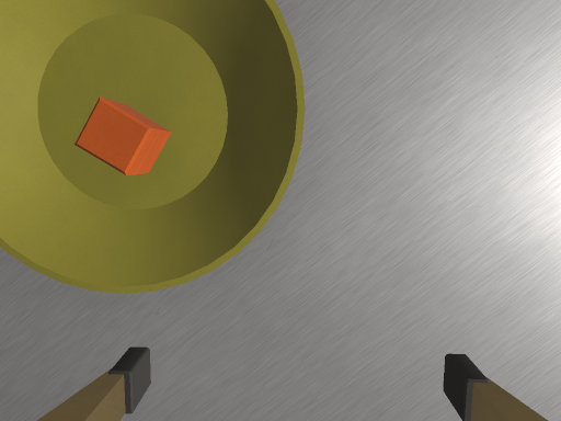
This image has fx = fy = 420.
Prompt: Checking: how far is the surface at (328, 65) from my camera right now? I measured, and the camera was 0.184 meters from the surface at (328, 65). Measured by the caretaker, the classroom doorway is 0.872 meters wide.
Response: 0.184 meters

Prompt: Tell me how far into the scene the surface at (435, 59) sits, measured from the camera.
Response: 0.183 meters

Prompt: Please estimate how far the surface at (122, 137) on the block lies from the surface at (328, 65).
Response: 0.093 meters

